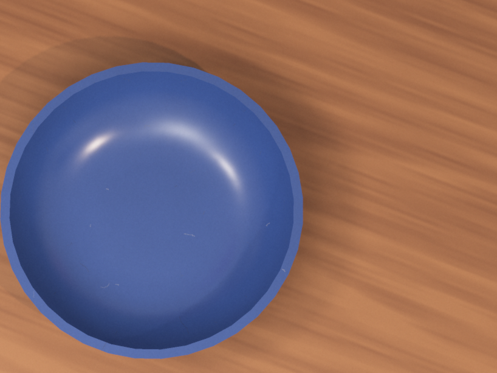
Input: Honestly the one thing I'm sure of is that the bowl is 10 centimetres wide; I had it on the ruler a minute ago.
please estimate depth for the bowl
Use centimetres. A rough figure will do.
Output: It's 85 centimetres away.
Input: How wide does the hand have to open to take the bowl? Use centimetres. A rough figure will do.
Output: 10 centimetres wide.
